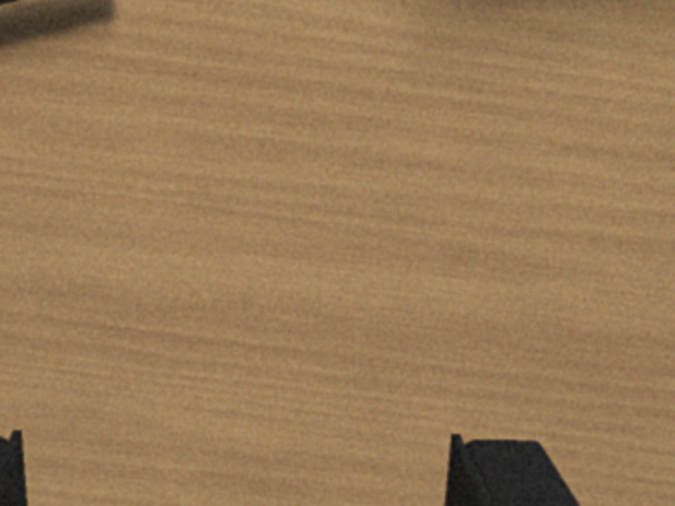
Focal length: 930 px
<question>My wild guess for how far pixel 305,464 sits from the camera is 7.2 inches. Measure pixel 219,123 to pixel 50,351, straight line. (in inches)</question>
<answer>Roughly 2.7 inches in a straight line.</answer>
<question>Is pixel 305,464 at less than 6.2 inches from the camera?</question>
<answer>No.</answer>
